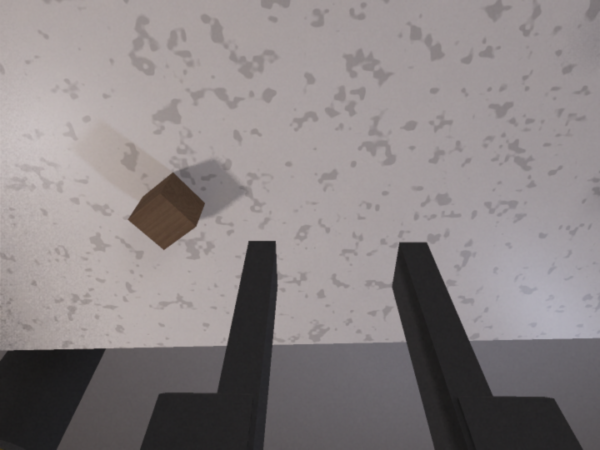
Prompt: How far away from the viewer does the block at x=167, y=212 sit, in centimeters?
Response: Roughly 20.9 centimetres.

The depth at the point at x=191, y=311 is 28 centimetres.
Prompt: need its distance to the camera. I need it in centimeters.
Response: 28 centimetres, as you mentioned.

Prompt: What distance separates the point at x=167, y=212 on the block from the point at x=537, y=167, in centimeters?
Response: I get 20.3 centimetres.

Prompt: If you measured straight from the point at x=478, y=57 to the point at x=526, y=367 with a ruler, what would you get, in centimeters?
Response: I get 186.8 centimetres.

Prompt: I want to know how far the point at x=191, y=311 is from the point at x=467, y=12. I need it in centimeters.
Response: Straight line: 23.9 centimetres.

